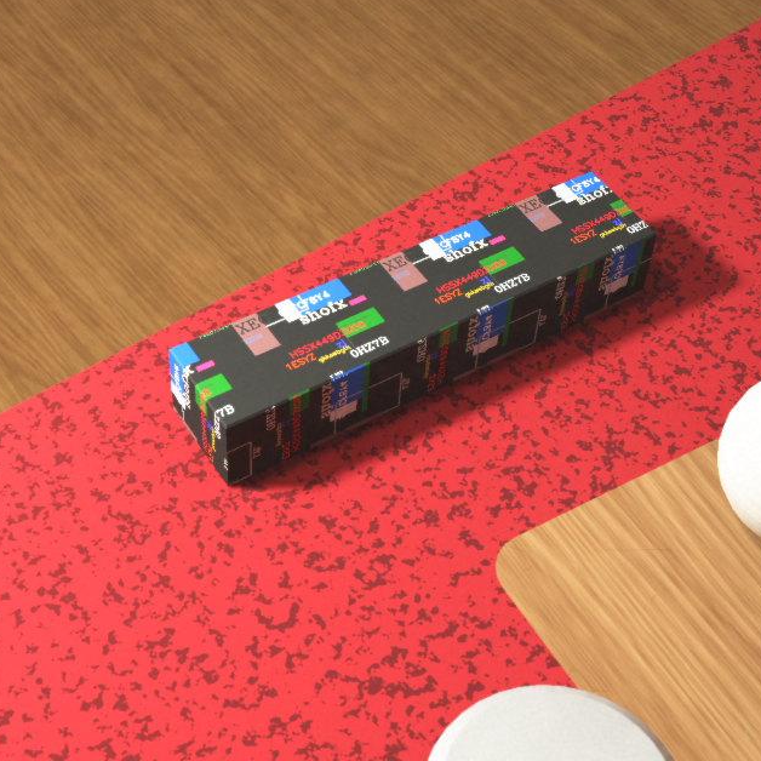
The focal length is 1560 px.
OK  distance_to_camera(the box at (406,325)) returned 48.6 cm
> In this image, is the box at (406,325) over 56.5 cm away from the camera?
no
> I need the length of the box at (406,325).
16.6 cm
